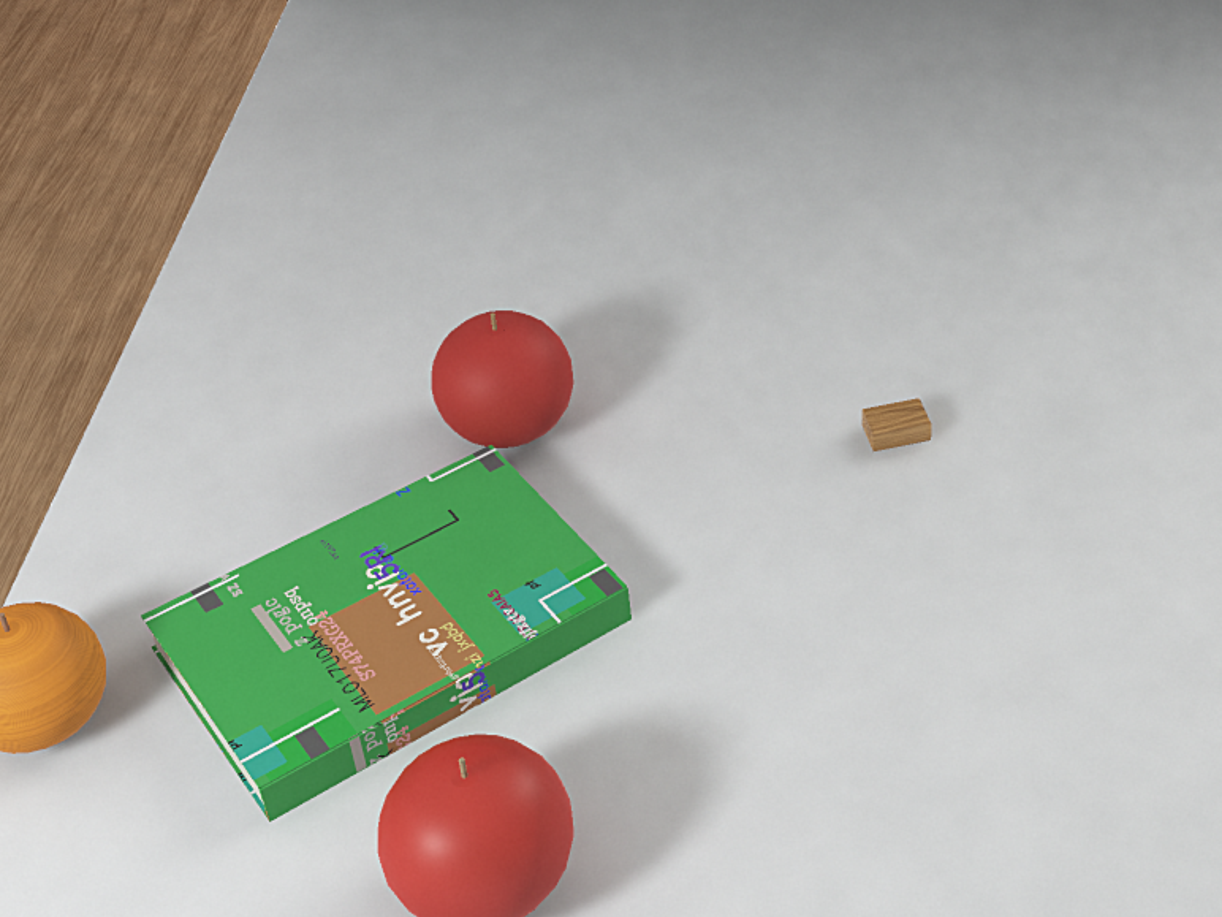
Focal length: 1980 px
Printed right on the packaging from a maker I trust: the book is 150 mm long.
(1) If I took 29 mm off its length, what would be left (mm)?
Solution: 121 mm
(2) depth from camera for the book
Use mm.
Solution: 730 mm
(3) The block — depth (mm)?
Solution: 829 mm
